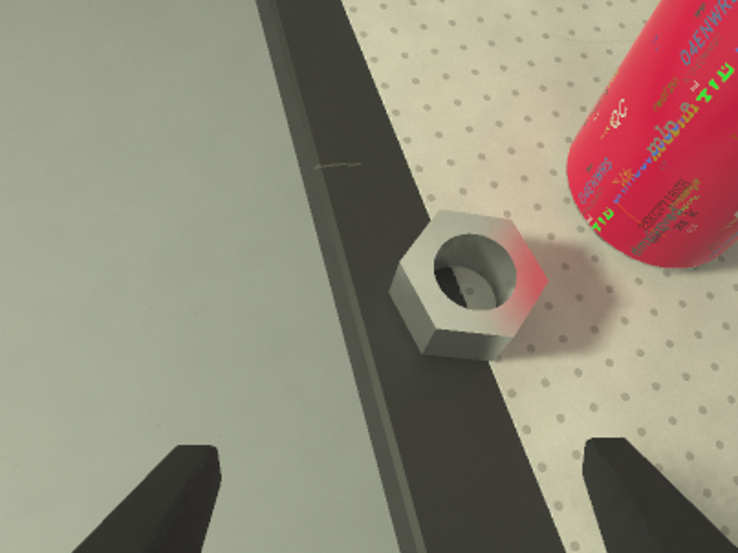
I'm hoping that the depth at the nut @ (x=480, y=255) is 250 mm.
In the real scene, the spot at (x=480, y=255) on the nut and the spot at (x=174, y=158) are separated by 1105 mm, point to point.
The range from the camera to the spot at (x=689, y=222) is 205 mm.
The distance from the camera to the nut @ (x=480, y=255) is 215 mm.
